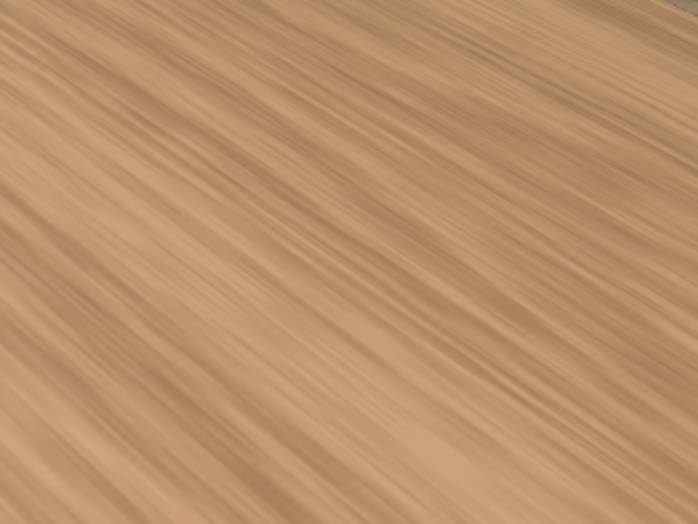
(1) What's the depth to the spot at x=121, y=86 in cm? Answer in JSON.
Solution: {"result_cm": 27.6}
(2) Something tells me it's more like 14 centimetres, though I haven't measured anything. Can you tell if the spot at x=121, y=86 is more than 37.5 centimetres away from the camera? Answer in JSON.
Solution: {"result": false}
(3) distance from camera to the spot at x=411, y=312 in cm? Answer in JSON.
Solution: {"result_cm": 22.6}
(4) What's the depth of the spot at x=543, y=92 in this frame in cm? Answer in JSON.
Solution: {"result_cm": 30.1}
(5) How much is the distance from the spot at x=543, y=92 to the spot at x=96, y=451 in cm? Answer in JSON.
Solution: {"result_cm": 16.7}
